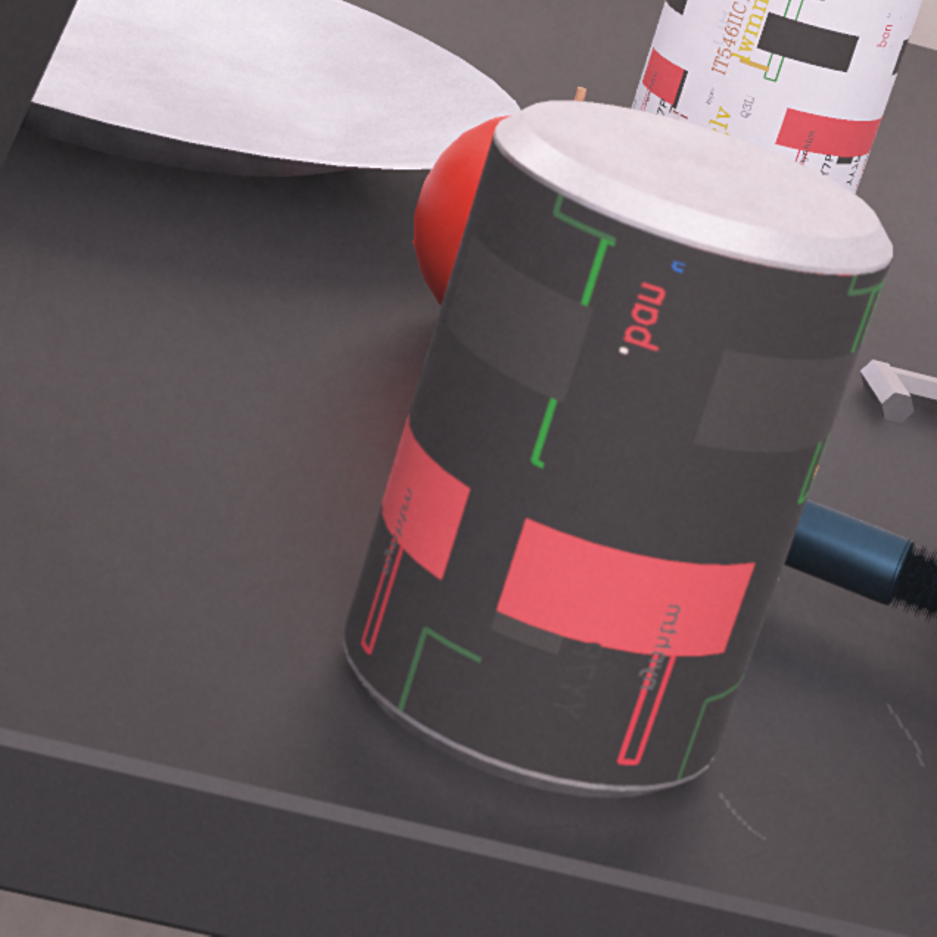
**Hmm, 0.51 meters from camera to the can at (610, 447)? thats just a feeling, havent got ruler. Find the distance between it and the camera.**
Approx. 0.45 meters.

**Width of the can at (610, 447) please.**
Approx. 0.07 meters.

